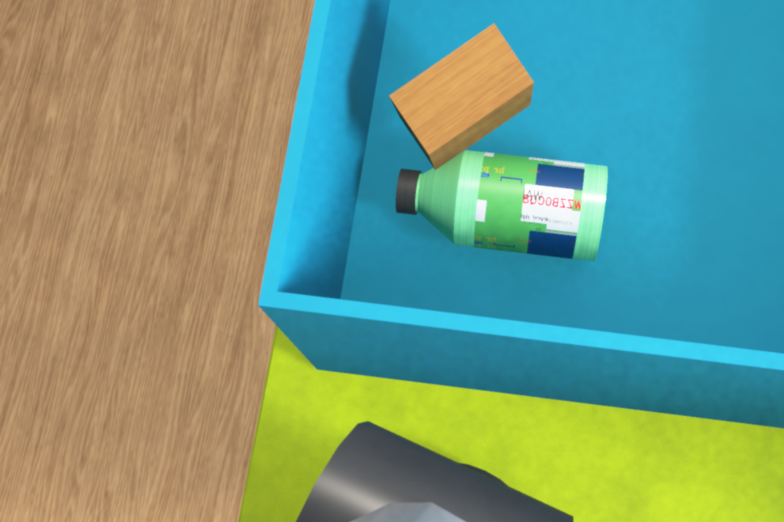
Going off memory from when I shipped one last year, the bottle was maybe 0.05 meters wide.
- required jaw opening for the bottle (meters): 0.06
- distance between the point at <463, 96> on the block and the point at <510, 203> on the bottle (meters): 0.08
